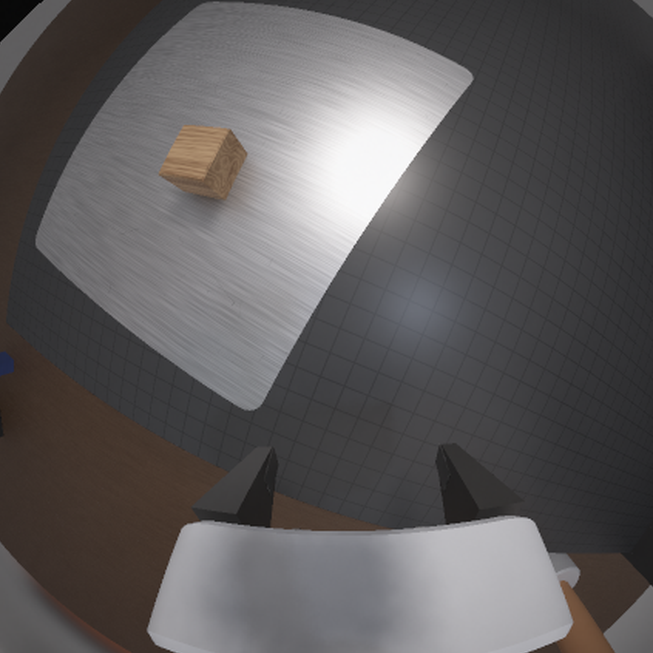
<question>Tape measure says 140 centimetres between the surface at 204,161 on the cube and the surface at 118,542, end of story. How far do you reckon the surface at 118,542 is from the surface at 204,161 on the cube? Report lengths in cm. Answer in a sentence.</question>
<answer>In the real scene, the surface at 204,161 on the cube and the surface at 118,542 are separated by 140 centimetres, point to point.</answer>
